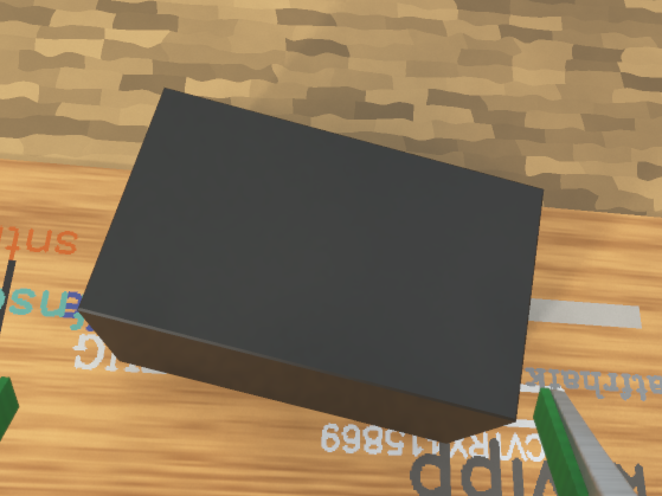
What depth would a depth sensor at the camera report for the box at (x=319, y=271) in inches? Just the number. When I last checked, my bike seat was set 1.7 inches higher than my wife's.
8.9

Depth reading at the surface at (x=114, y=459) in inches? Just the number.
10.7

